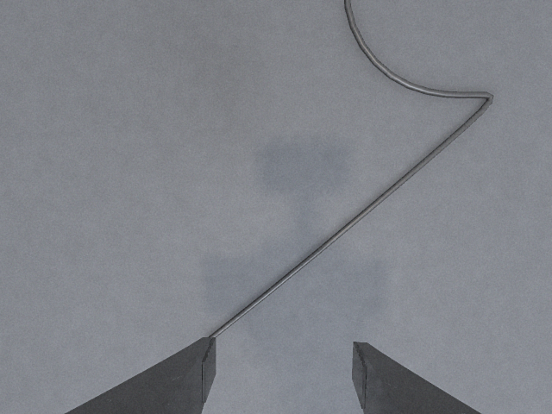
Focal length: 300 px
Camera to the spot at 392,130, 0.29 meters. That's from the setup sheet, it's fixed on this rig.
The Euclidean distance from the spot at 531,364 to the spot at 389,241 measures 0.21 meters.
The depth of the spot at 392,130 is 0.29 meters.
